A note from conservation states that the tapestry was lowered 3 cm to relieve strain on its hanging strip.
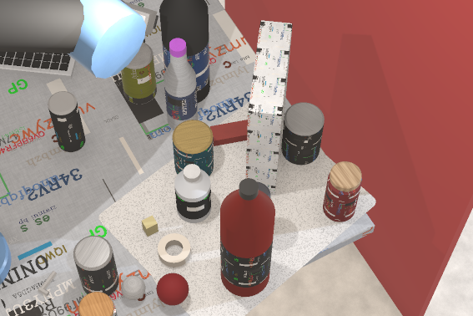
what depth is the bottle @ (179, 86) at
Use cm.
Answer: 177 cm
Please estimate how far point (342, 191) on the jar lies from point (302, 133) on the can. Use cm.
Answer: 14 cm
